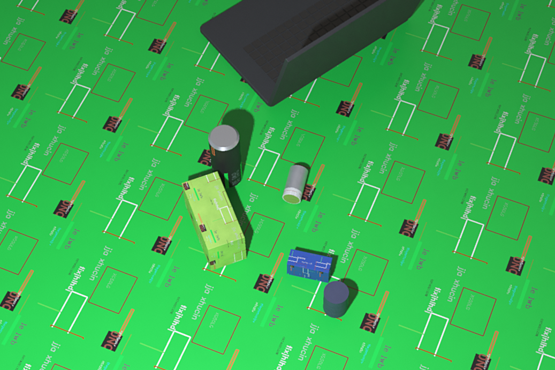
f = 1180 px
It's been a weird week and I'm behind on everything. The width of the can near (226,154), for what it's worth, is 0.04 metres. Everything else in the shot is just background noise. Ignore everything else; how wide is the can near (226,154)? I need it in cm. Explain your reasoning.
True span = 4.0 cm (from the question)
Answer: 4.0 cm
